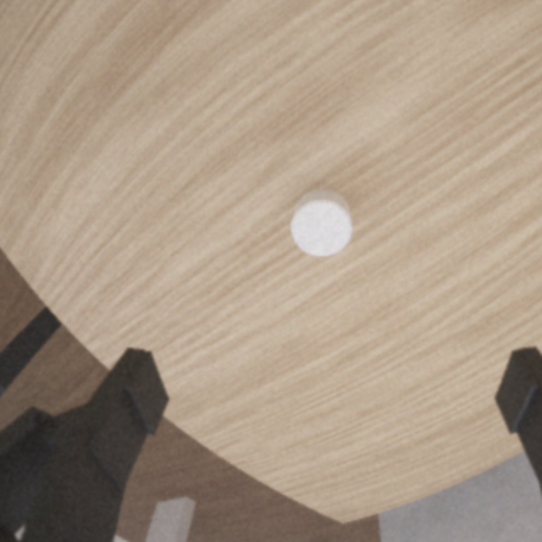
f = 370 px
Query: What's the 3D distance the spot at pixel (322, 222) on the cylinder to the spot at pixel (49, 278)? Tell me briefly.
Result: About 24.8cm, straight-line.
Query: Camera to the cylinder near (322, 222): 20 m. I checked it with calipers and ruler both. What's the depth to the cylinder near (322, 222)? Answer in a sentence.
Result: That 20 m doesn't fit this picture. I'd estimate 20.4cm.
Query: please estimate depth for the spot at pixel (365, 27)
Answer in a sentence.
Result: It's 16.9cm away.
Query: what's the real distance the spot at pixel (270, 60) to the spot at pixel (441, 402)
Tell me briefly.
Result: 30.9cm or so.
